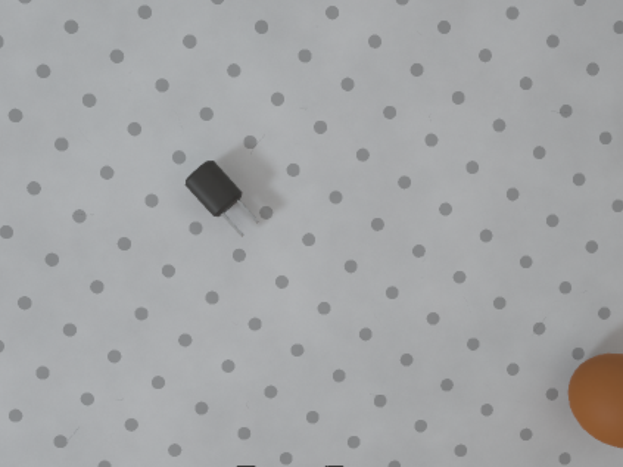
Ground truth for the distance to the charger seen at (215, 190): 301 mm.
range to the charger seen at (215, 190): 301 mm
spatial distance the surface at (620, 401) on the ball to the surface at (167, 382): 276 mm
